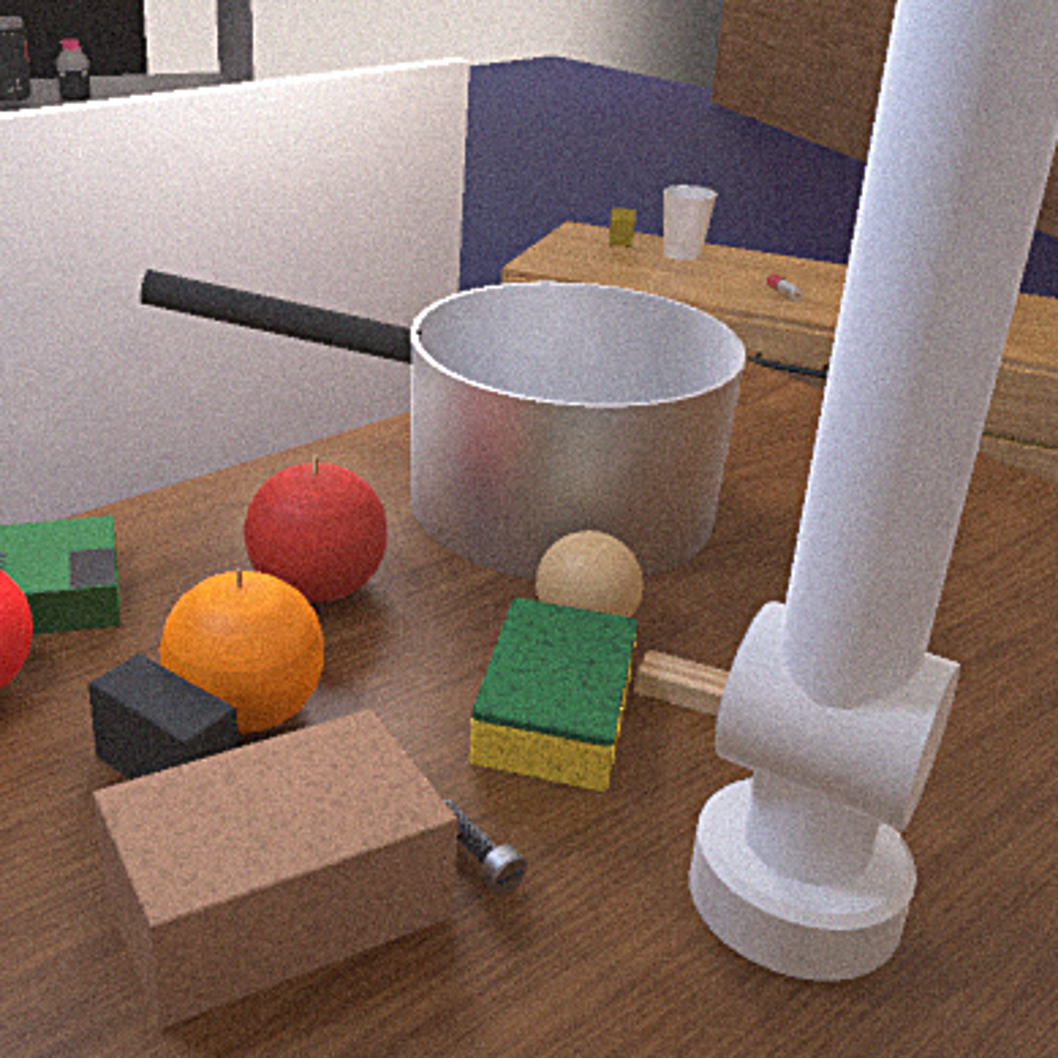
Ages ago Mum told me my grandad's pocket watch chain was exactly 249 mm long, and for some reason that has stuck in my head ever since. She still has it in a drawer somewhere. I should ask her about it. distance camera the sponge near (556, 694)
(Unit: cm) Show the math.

Physical span: about 6.5 cm
Opposite edges: (485, 678), (623, 705)
Apparent span = sqrt((623 - 485)^2 + (705 - 678)^2) = 141 px
Focal length: about 1270 px
Depth = focal length * physical span / apparent span = 1270 * 6.5 / 141 = 58.5 cm
